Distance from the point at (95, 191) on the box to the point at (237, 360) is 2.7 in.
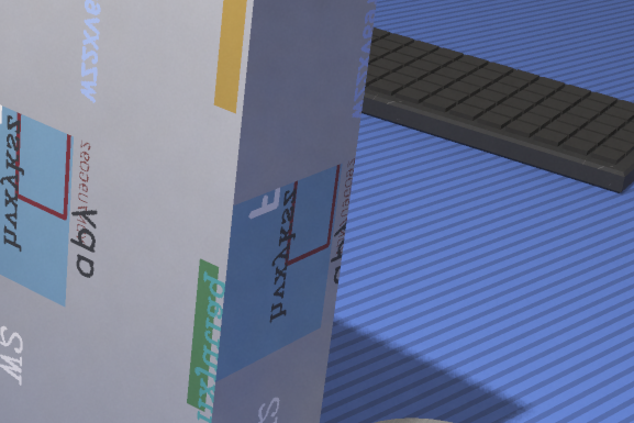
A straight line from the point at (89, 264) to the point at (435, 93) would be 21.1 in long.
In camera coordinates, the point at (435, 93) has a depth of 39.6 in.
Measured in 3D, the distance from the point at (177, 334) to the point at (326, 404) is 7.5 in.
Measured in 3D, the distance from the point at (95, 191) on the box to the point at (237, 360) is 2.7 in.
